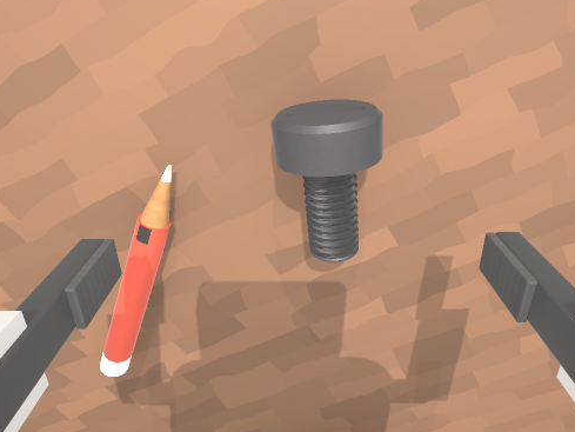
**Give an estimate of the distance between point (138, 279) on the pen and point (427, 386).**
5.1 inches

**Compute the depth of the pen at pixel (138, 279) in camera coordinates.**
5.6 inches

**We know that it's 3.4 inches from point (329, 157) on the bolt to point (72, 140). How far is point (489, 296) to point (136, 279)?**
5.1 inches

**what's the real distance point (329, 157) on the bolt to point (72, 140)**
3.4 inches

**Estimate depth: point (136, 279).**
5.6 inches

